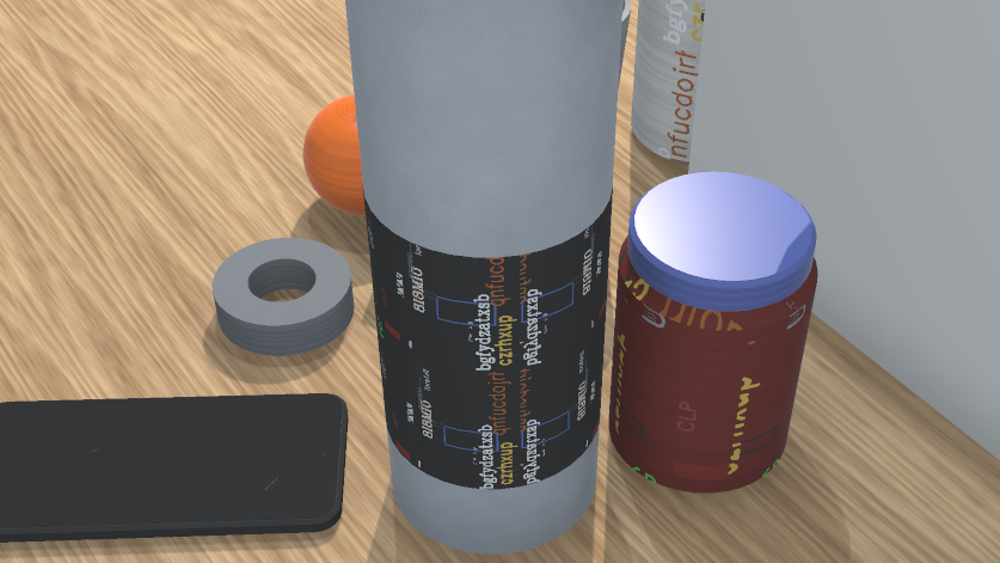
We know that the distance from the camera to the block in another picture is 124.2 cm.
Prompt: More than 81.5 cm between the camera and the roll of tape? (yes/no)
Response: no

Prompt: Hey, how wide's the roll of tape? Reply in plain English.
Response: Close to 6.3 cm.

